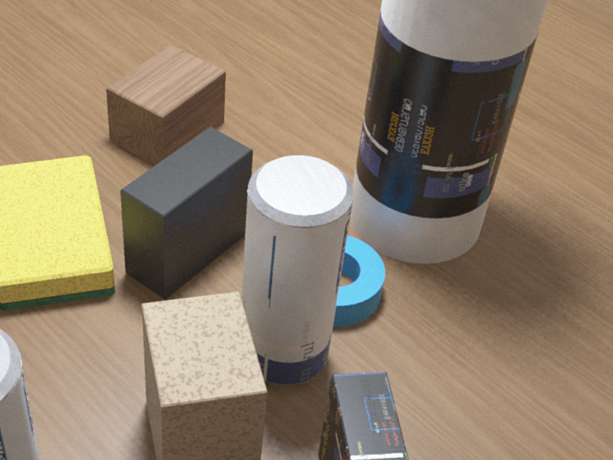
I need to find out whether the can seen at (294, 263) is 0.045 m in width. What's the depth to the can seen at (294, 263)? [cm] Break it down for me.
Real span ≈ 5.1 cm
Edges: (243, 267), (340, 273)
Span in the image = √((340 - 243)² + (273 - 267)²) = 97 px
Focal length ≈ 1020 px
Depth = focal length · real span / span in the image = 1020 · 5.1 / 97 = 53.6 cm
